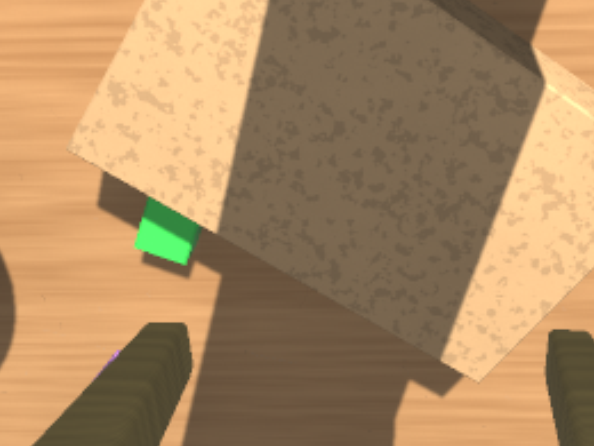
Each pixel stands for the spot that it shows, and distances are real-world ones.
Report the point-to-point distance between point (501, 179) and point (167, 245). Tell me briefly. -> Close to 0.111m.
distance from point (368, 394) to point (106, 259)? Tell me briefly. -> I'd say 0.109m.
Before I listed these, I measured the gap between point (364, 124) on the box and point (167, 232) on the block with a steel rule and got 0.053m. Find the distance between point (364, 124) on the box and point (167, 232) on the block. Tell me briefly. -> I'll go with the given 0.053m.
